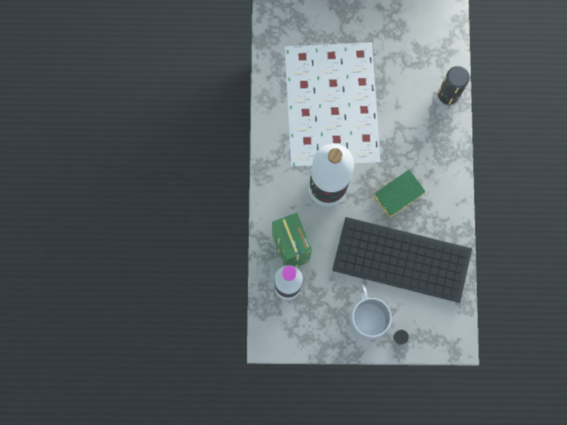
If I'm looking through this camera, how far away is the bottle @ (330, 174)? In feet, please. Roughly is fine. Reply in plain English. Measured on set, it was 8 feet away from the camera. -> 8 feet.
